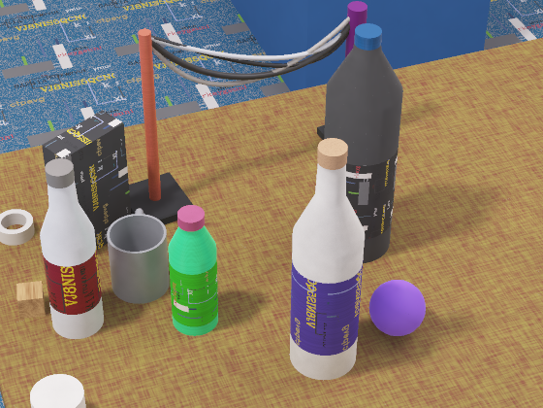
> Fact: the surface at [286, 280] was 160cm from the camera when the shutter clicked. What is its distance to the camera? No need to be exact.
160cm.
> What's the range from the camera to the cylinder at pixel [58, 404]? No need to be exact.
138cm.
